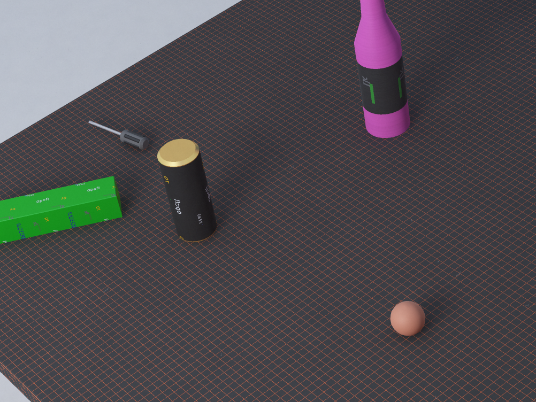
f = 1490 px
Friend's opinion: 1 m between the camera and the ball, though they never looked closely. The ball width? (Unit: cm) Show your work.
Depth ≈ 169.4 cm
Edges: (390, 318), (425, 318)
Apparent size = 425 - 390 = 35 px
True size = depth × apparent size / focal length = 169.4 × 35 / 1490 = 4.0 cm
